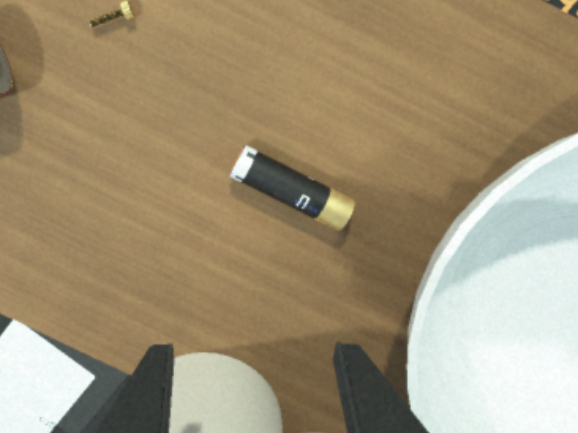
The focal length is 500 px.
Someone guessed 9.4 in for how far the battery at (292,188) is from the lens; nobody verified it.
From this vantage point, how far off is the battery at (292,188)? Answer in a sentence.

The range from the camera to the battery at (292,188) is 7.8 in.

